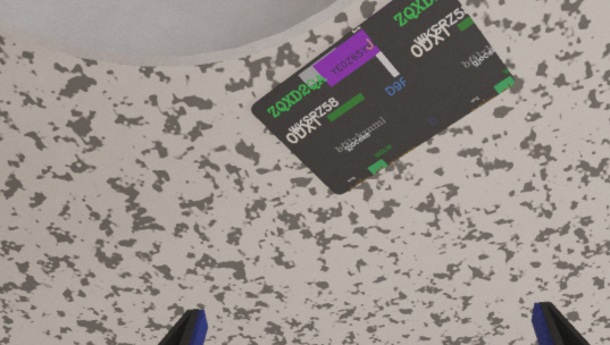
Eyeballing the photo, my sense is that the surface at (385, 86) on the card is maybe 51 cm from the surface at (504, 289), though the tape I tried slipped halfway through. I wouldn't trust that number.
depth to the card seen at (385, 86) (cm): 22.3
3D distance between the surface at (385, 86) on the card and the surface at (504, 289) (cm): 12.3
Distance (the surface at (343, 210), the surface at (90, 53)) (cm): 12.9
